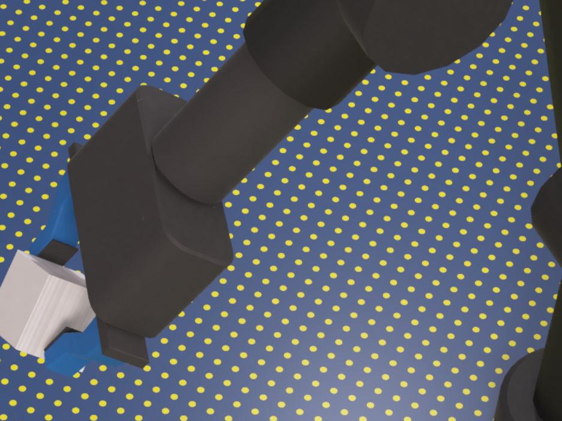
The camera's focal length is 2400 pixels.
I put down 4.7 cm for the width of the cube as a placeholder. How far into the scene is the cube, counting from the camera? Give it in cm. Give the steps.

Real size ≈ 4.5 cm
Opposite edges: (0, 289), (85, 328)
Size in pixels = √((85 - 0)² + (328 - 289)²) = 94 px
Depth = focal length · real size / size in pixels = 2400 · 4.5 / 94 = 114.9 cm
